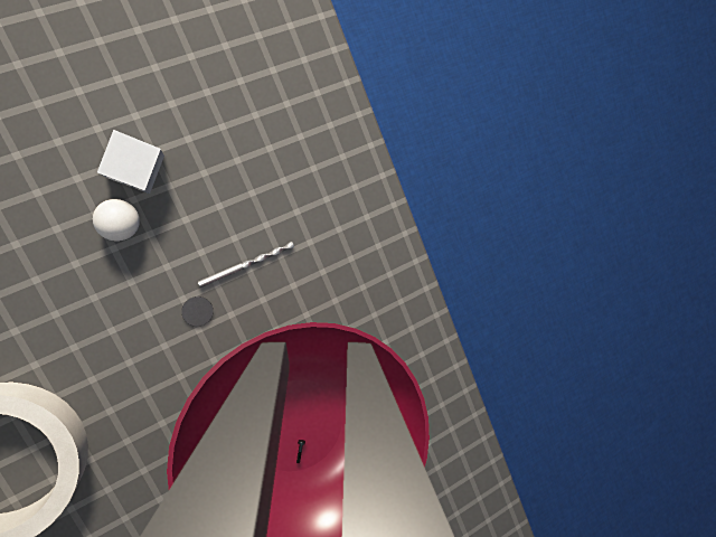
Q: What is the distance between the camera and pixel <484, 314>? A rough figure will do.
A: 1.17 m
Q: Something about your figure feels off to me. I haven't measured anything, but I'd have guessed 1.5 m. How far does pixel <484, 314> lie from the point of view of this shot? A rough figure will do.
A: 1.17 m
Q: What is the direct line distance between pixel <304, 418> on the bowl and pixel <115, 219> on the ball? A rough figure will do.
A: 0.2 m
